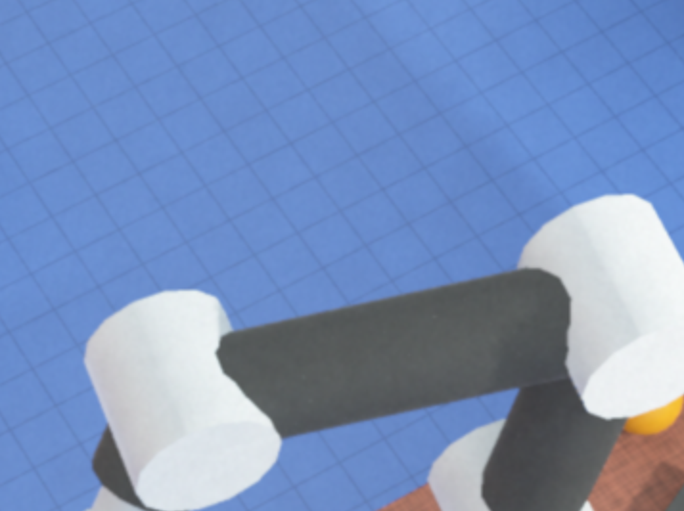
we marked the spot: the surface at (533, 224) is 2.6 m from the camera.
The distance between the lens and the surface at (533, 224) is 2.6 m.
